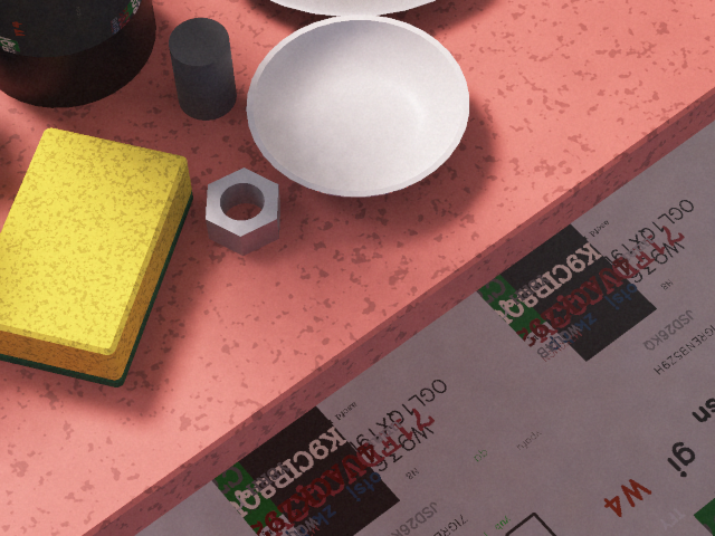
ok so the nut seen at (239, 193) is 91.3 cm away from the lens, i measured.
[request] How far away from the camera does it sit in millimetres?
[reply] 913 mm
